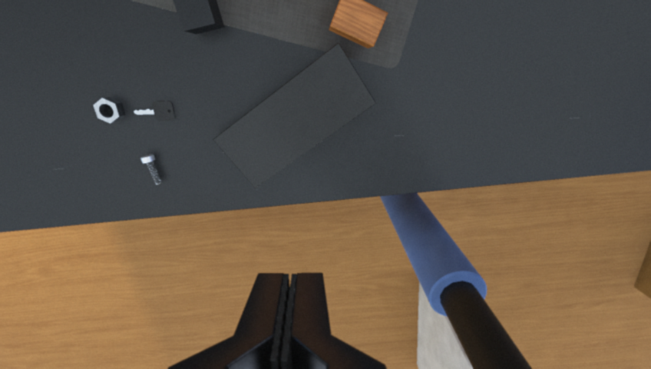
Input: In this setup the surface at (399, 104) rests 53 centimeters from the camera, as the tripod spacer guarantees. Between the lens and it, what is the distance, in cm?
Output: 53 centimeters
